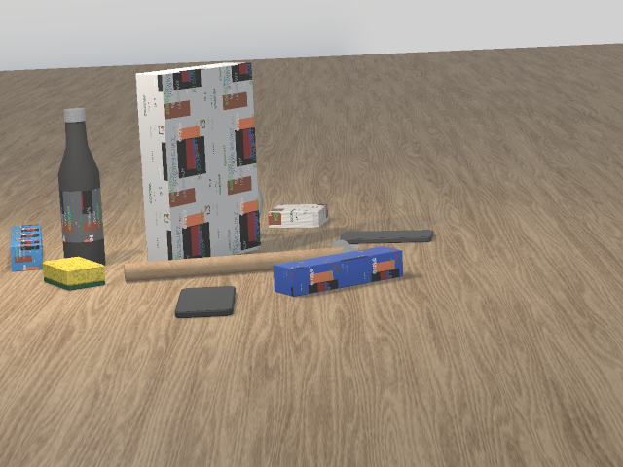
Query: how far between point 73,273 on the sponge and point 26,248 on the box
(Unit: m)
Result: 0.18 metres
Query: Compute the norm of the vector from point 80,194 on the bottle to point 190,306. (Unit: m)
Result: 0.39 metres
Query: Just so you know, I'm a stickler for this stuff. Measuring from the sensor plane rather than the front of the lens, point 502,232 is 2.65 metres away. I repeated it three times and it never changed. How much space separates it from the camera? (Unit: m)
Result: 2.65 metres
